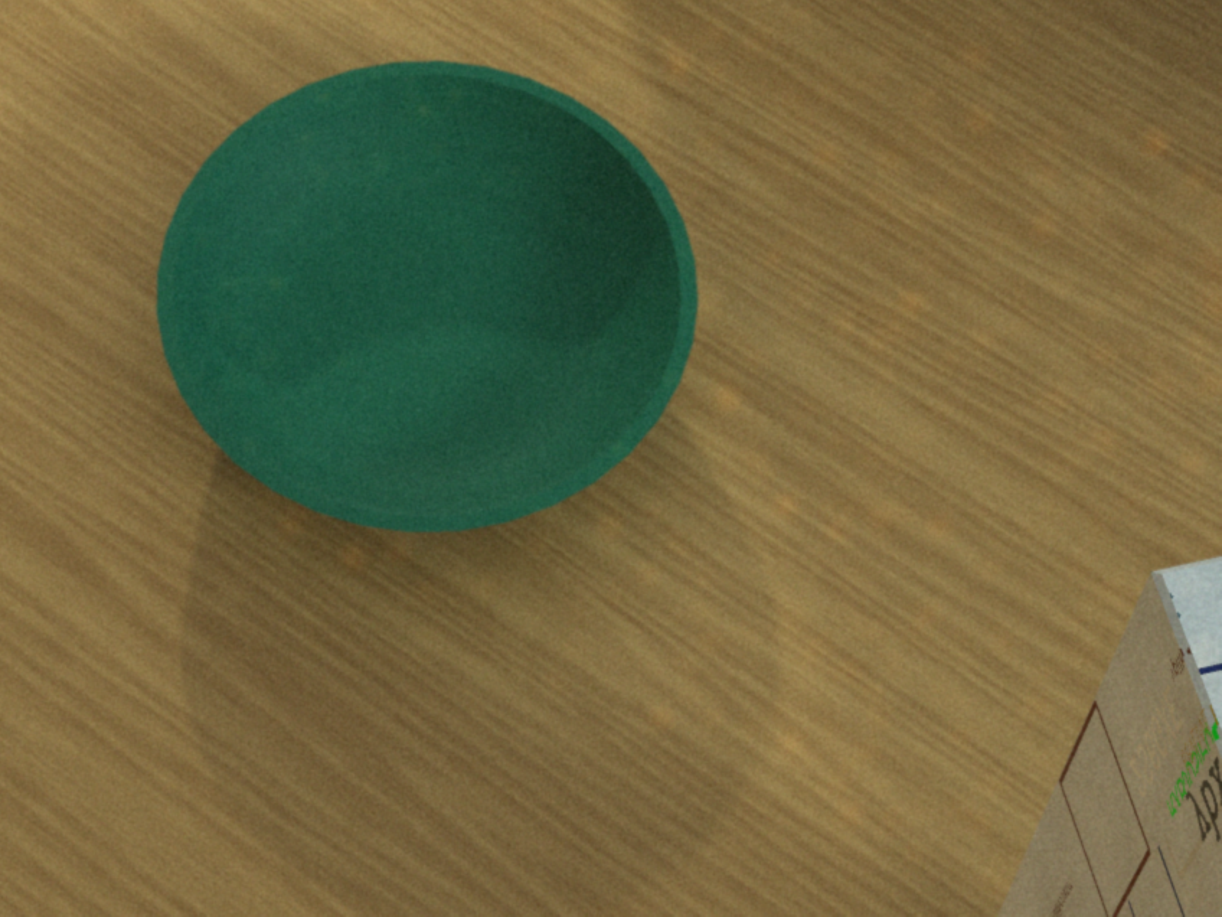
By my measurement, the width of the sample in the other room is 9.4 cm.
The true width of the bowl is 10 cm.
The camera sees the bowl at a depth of 63 cm.
